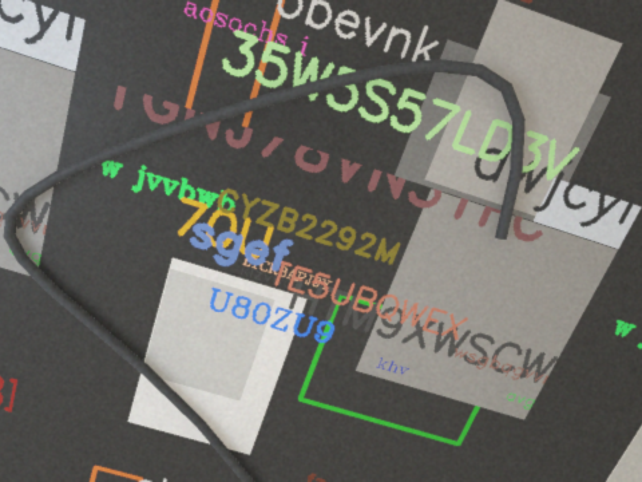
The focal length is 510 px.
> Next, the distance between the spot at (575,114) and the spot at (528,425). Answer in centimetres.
Around 13.3 centimeters, point to point.
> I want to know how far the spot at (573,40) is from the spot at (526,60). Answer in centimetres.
About 1.7 centimeters, straight-line.
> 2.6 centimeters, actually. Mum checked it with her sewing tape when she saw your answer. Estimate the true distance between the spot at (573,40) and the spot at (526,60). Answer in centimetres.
I get 2.6 centimeters.
